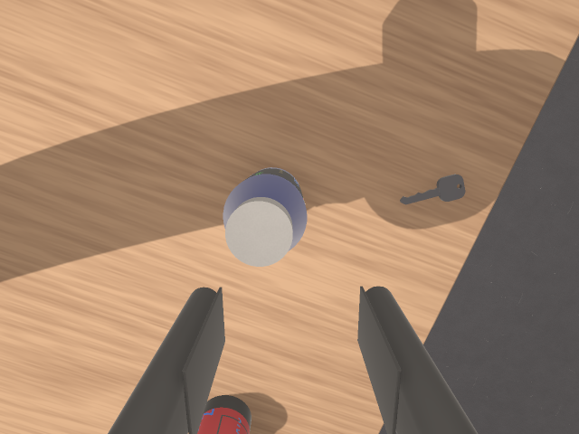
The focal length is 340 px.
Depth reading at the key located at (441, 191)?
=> Roughly 0.264 metres from the viewpoint.
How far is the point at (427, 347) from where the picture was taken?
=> The camera is 1.204 metres from the point at (427, 347).
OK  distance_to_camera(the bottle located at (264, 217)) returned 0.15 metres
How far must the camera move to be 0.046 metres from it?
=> That would be 0.104 metres.
